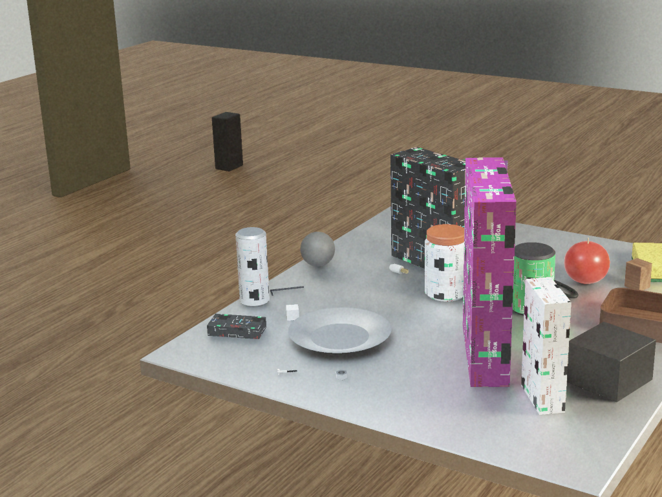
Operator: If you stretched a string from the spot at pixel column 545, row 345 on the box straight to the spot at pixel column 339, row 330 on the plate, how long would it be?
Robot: About 1.4 feet
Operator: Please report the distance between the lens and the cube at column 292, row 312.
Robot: About 6.2 feet
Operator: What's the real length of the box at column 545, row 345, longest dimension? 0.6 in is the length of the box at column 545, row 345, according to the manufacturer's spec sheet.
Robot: Roughly 0.6 feet. The 0.6 in figure must have the wrong number or unit.
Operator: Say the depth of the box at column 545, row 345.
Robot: About 5 feet
